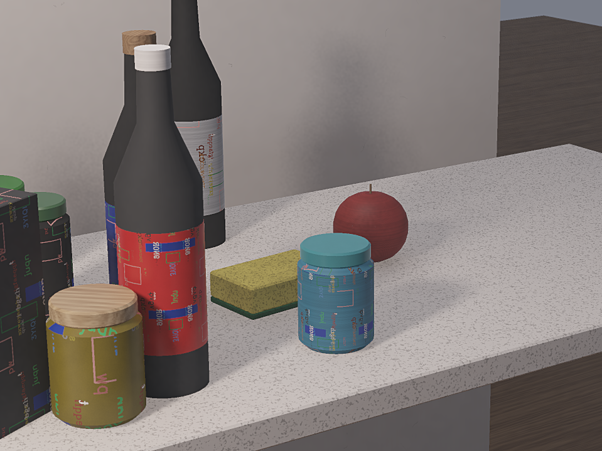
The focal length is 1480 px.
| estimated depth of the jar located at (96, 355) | 119.9 cm |
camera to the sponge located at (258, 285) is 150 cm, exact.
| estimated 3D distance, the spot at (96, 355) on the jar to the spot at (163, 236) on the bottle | 12 cm |
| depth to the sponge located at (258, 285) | 150 cm |
